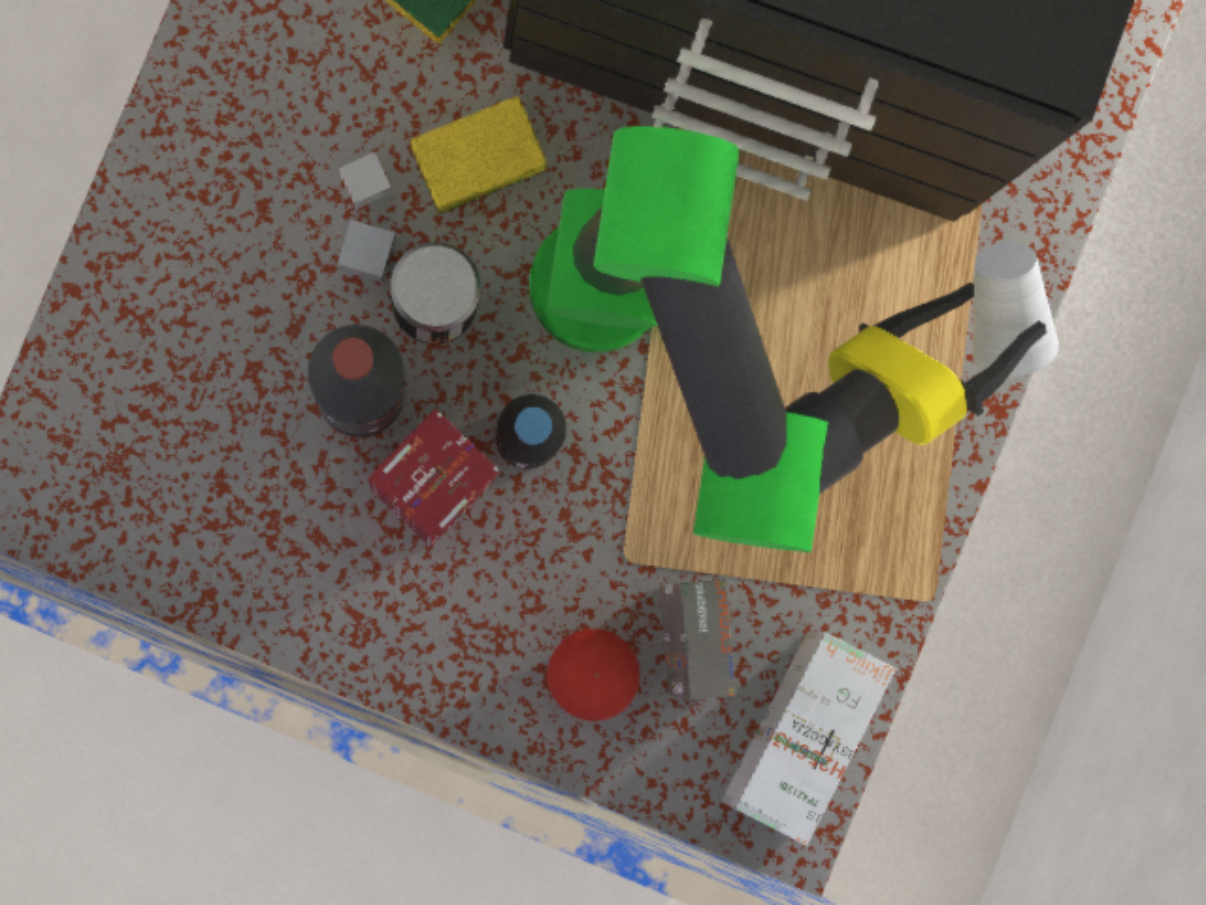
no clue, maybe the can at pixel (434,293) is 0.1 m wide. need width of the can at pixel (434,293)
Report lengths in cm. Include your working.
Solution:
Distance from the camera ≈ 224.5 cm
Opposite edges: (391, 293), (479, 293)
Size in pixels = 479 - 391 = 88 px
Focal length ≈ 2750 px
True size = distance from the camera × size in pixels / focal length = 224.5 × 88 / 2750 = 7.2 cm
